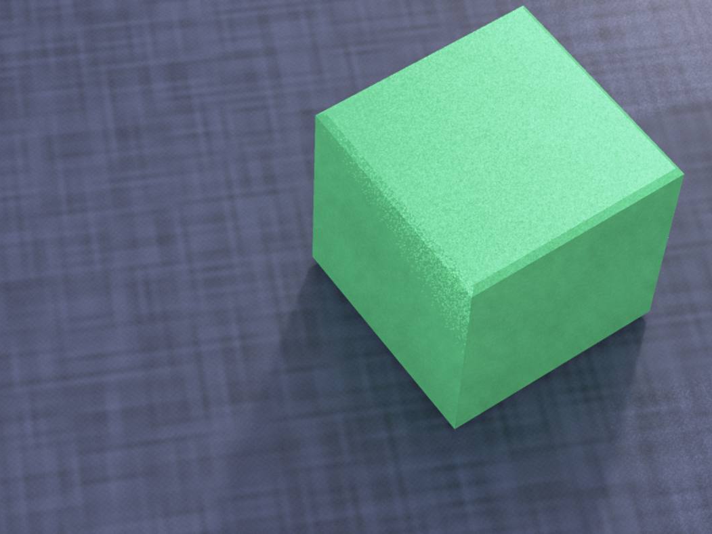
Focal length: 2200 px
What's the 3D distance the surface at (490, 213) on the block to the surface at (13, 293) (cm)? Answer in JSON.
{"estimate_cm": 9.9}
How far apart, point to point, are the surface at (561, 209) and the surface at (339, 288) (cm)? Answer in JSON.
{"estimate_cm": 5.9}
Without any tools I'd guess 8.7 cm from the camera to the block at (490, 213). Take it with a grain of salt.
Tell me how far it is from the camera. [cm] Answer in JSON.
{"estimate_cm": 37.4}
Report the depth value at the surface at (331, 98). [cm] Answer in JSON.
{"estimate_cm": 44.6}
